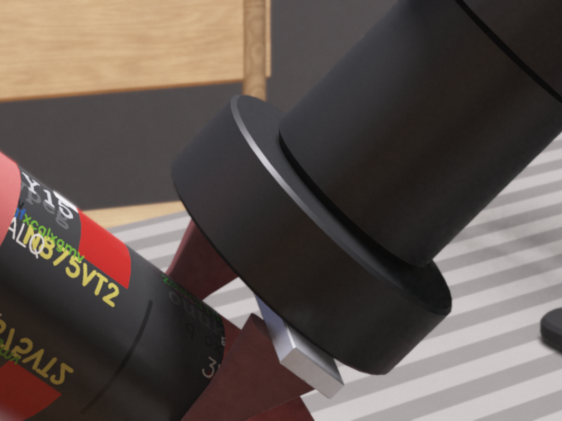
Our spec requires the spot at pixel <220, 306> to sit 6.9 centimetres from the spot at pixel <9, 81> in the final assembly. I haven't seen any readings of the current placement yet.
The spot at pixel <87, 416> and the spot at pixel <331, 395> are 6.6 centimetres apart.
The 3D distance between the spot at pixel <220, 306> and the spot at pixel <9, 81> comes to 144.4 centimetres.
